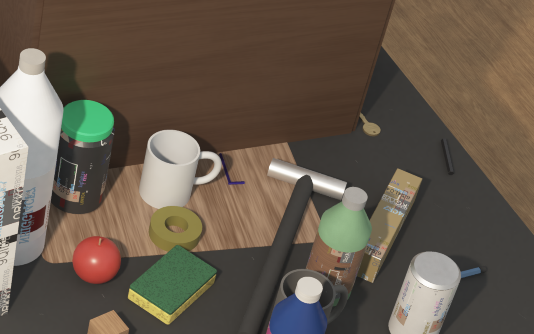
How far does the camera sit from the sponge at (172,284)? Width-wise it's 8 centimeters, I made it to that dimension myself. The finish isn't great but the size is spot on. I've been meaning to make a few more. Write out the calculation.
Actual size ≈ 8.0 cm (your figure)
Opposite edges: (154, 264), (190, 304)
Size in pixels = √((190 - 154)² + (304 - 264)²) = 54 px
Focal length ≈ 1590 px
Depth = focal length · actual size / size in pixels = 1590 · 8.0 / 54 = 235.6 cm
